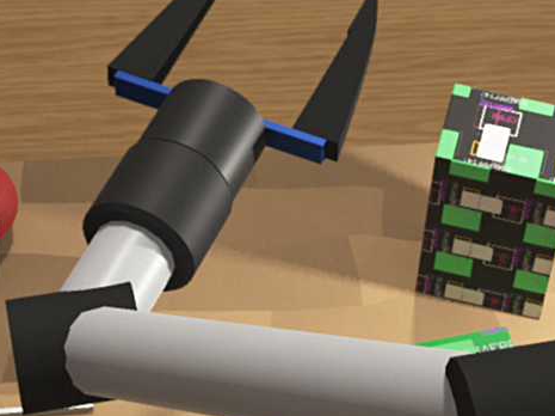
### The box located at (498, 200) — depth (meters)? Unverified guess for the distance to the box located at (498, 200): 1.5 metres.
About 1.38 metres from the camera.

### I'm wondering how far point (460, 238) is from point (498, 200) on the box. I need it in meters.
That's roughly 0.06 metres.

